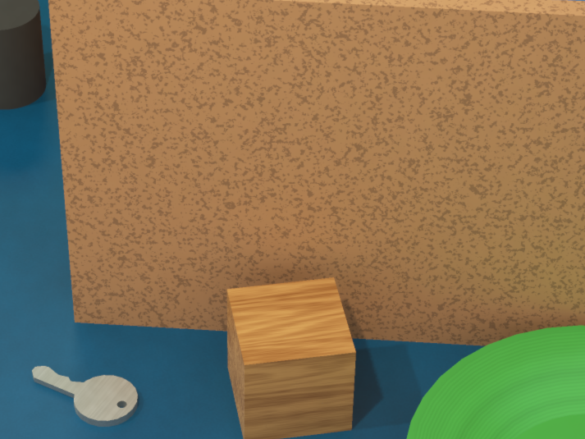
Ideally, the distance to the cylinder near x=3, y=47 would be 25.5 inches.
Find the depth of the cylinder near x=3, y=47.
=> 35.1 inches
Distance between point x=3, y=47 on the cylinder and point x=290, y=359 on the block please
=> 10.1 inches
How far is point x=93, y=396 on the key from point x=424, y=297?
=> 5.6 inches
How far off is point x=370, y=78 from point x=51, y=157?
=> 9.1 inches
